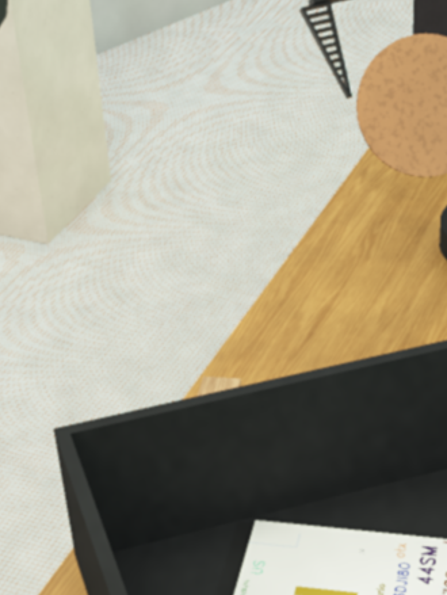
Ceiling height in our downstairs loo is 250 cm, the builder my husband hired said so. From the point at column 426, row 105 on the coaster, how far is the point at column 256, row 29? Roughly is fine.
About 311 cm
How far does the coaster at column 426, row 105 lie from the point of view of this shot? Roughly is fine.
About 97 cm
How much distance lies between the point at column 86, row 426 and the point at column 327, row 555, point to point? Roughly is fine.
About 20 cm
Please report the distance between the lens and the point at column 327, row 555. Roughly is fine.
About 102 cm
